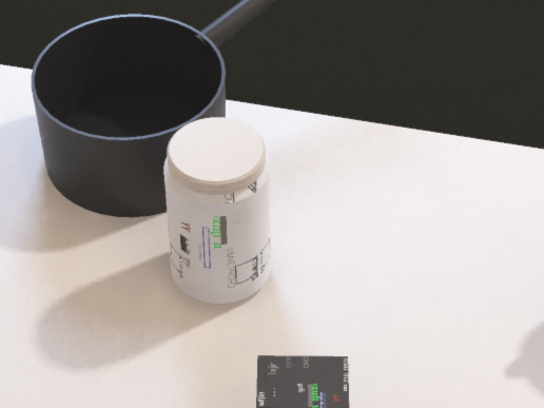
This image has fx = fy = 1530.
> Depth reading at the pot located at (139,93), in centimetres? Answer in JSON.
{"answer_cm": 146}
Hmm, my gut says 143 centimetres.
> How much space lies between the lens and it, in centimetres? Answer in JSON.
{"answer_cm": 146}
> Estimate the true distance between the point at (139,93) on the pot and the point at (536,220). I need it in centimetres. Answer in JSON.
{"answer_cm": 39.6}
